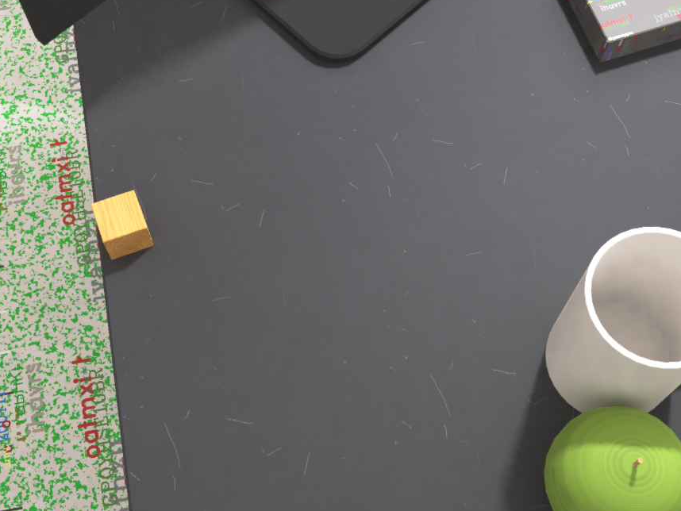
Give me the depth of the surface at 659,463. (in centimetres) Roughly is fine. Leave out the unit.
55
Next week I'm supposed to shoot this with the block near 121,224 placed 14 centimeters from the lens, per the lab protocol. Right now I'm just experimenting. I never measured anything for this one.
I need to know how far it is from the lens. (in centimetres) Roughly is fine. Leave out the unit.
65
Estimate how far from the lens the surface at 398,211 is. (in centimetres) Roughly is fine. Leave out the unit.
69
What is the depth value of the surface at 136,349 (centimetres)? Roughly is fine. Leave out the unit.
65
